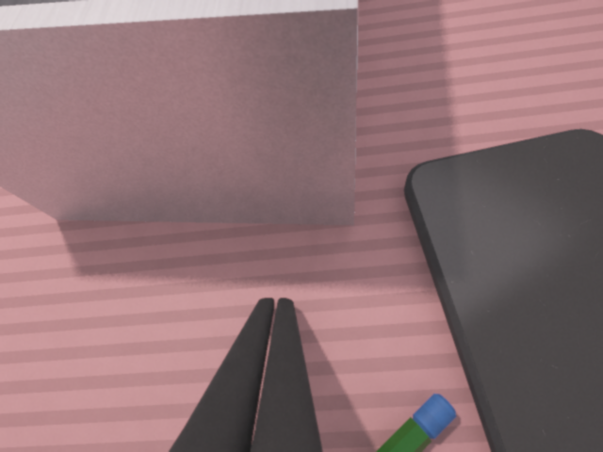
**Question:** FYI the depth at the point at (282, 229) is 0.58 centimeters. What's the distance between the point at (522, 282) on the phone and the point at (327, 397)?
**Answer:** 7.1 centimeters.

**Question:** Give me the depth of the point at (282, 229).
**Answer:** About 14.5 centimeters, going by the photo. Is 0.58 centimeters a typo?

